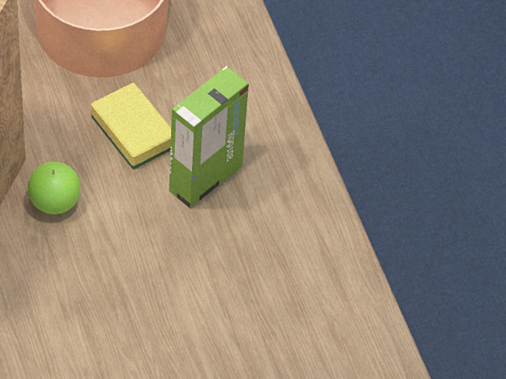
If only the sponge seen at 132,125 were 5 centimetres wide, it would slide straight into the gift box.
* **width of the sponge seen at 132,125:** 7 centimetres.
